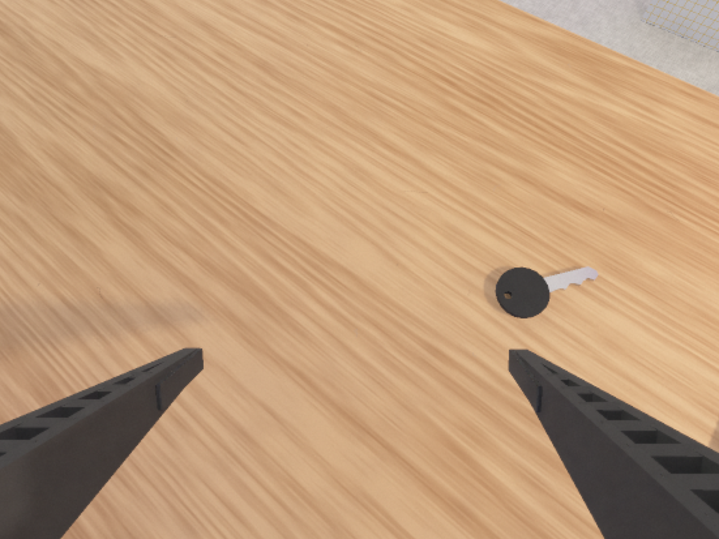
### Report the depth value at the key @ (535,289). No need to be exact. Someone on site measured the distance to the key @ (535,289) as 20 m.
I think there's been a mix-up: it looks like 20 cm, not 20 m.

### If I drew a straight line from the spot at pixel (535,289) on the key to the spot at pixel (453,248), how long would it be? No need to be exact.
5 cm.

